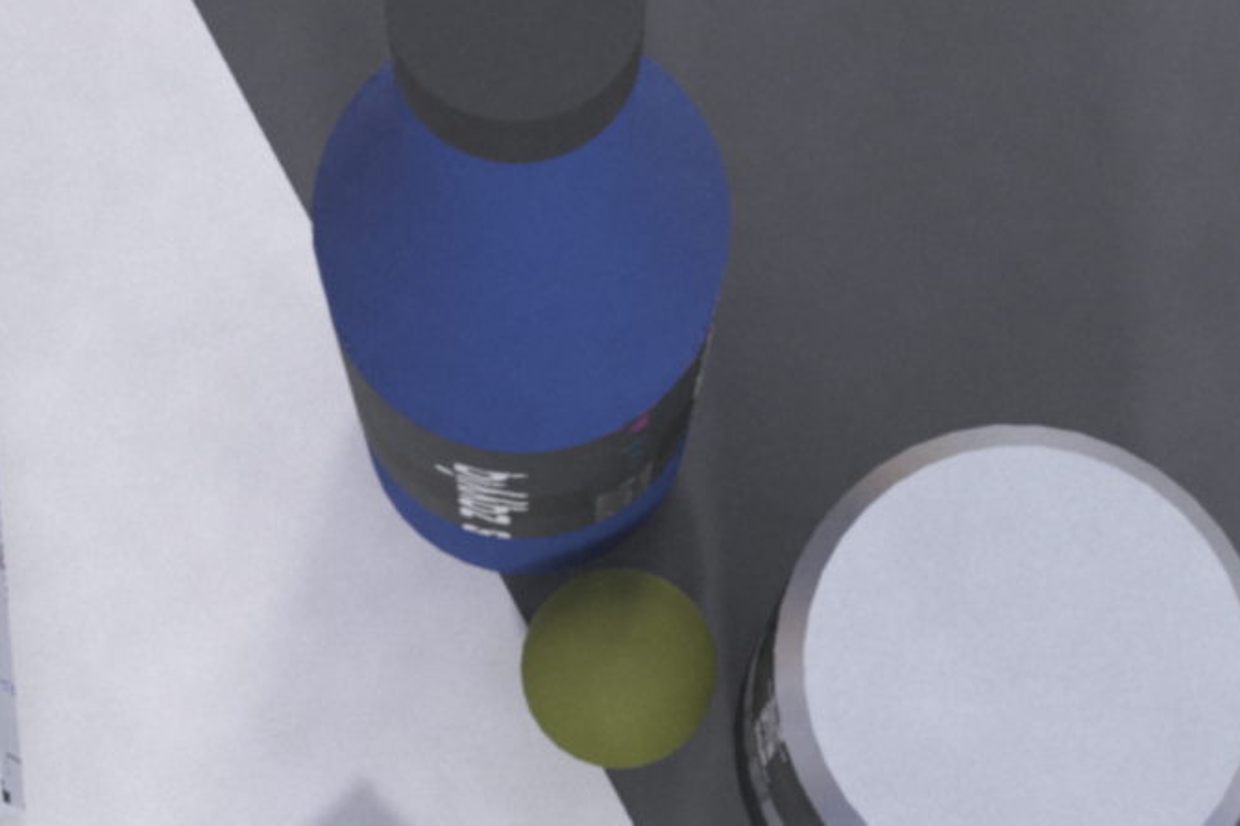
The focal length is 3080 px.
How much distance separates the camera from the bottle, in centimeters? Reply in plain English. I'd estimate 39.1 cm.
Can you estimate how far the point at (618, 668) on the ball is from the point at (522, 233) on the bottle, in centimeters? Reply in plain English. 15.5 cm or so.
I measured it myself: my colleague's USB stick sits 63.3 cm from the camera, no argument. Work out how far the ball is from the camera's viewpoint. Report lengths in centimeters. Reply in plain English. Maybe 52.4 cm.
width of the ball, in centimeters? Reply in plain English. Approximately 3.4 cm.
